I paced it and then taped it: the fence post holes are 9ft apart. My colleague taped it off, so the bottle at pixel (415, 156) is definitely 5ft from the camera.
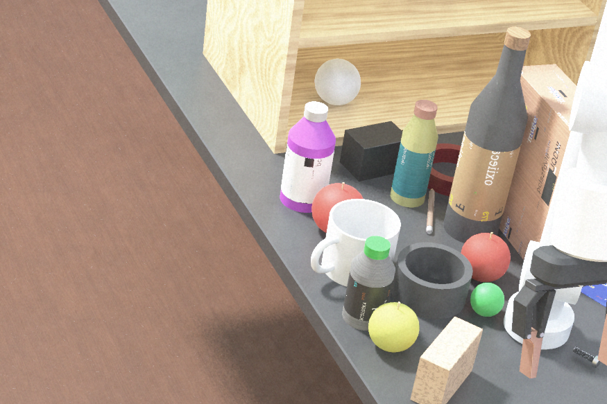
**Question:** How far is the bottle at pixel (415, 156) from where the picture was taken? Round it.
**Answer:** 5ft

